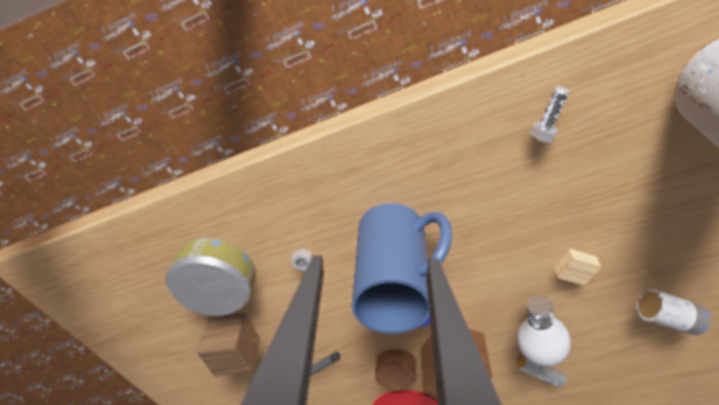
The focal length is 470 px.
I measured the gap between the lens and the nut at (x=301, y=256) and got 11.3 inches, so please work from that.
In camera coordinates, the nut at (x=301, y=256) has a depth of 11.3 inches.
